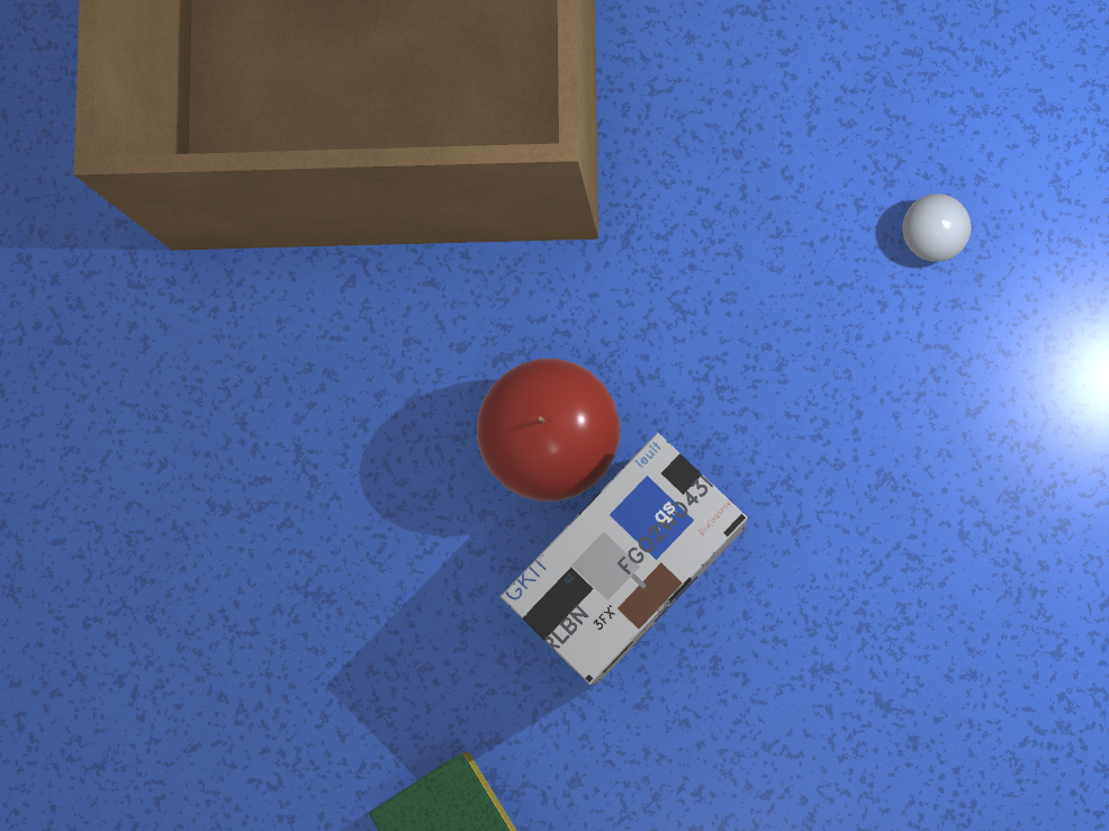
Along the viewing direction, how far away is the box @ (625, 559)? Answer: 96 centimeters
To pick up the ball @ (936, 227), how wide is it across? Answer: 4 centimeters
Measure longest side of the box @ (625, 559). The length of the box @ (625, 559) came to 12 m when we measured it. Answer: About 12 centimeters, going by the photo. Is 12 m a typo?
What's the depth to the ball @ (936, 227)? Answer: 103 centimeters
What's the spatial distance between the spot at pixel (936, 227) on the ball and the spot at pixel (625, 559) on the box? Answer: 27 centimeters
